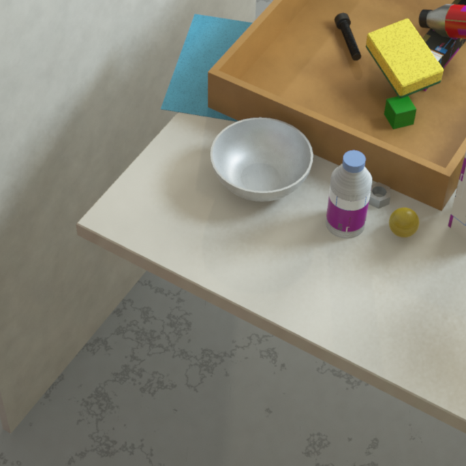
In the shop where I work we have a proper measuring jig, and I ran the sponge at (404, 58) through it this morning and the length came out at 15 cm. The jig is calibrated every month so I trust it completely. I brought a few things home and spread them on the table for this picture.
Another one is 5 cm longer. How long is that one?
20 cm.
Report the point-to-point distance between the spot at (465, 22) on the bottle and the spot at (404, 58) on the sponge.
15 cm.
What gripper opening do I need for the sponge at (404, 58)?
10 cm.
